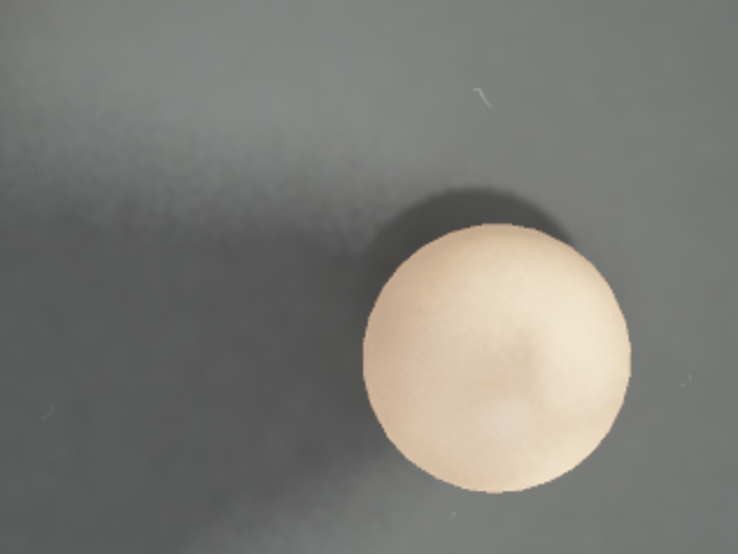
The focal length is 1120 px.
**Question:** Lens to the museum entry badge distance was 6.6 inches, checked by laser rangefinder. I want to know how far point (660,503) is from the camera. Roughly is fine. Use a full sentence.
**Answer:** Point (660,503) is at a depth of 11 inches.

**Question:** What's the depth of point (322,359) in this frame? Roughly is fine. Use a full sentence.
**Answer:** The scene depth at point (322,359) is 10 inches.

